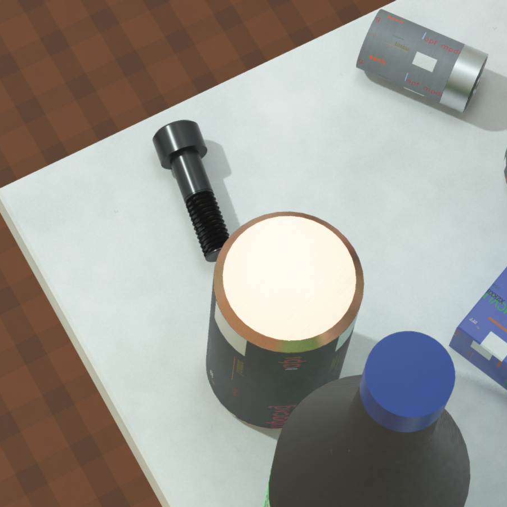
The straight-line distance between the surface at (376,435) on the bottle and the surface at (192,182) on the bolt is 32.9 centimetres.
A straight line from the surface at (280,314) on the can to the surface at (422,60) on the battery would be 21.1 centimetres long.
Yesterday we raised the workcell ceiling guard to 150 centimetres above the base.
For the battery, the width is 3.3 centimetres.
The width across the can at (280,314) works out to 6.5 centimetres.
